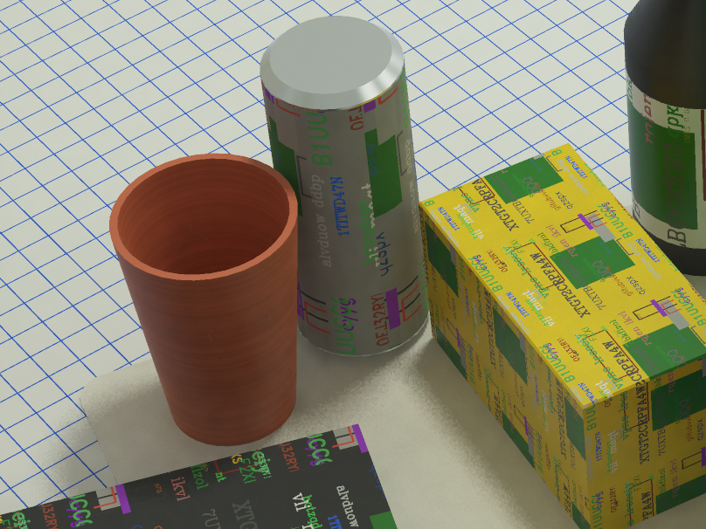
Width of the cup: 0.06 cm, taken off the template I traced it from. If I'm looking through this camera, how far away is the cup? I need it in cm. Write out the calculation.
0.06 cm can't be right, so I'll go by the picture.
Physical size: about 6.0 cm
Opposite edges: (132, 299), (296, 299)
Size in pixels = 296 - 132 = 164 px
Focal length: about 3420 px
Distance from the camera = focal length * physical size / size in pixels = 3420 * 6.0 / 164 = 125.1 cm
